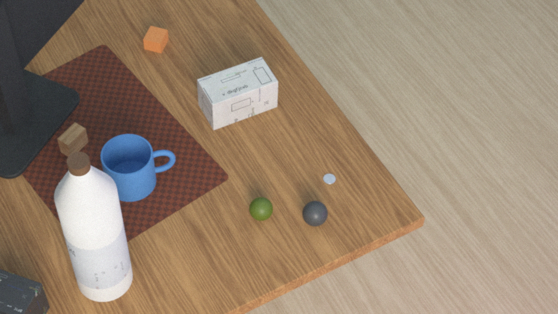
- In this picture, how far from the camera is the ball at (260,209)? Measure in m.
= 1.6
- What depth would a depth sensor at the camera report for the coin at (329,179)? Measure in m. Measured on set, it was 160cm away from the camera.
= 1.6
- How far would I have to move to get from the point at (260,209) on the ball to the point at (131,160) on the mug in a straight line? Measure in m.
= 0.24
